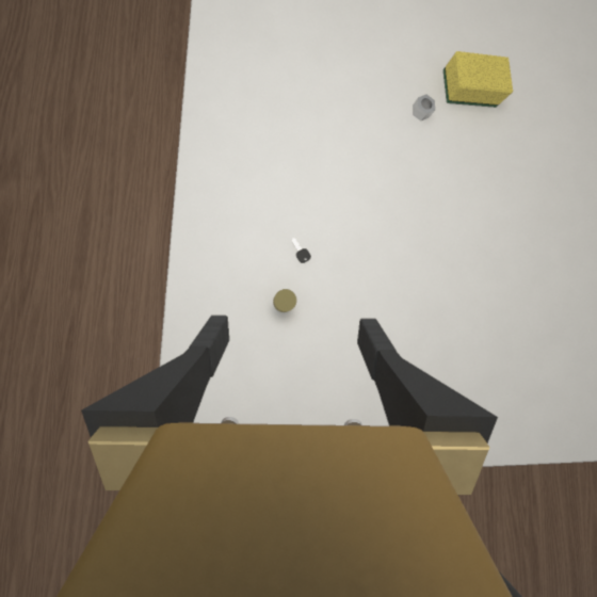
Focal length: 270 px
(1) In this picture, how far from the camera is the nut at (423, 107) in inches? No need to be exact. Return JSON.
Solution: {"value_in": 19}
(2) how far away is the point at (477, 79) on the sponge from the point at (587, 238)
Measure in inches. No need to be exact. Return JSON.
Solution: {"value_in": 14}
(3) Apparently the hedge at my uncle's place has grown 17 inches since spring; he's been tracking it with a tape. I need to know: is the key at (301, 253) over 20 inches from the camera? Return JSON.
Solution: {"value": false}
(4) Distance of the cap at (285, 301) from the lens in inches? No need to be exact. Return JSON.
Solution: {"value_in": 15}
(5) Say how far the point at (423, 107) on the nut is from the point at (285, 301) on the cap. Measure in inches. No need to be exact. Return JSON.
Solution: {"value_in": 17}
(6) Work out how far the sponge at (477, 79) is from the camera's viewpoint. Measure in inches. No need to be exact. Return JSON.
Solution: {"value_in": 18}
